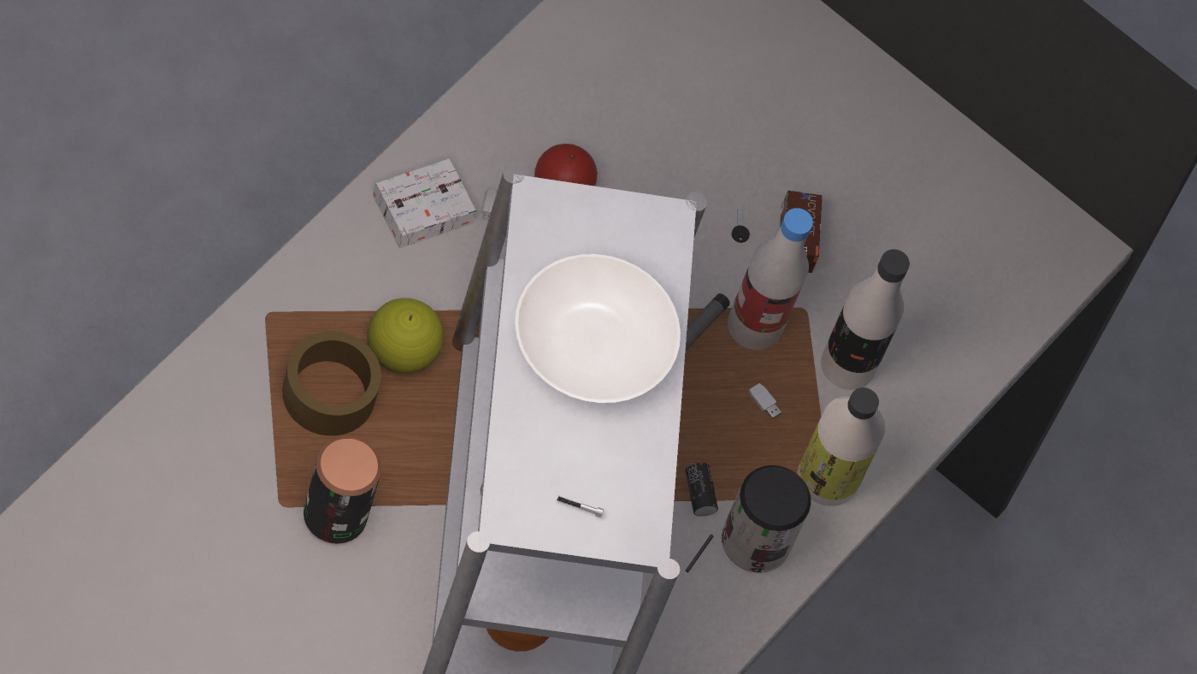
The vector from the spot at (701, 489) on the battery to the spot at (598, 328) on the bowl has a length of 38 centimetres.
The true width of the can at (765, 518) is 7 centimetres.
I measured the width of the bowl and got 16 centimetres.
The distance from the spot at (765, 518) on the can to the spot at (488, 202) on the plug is 49 centimetres.
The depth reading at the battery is 509 centimetres.
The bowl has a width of 16 centimetres.
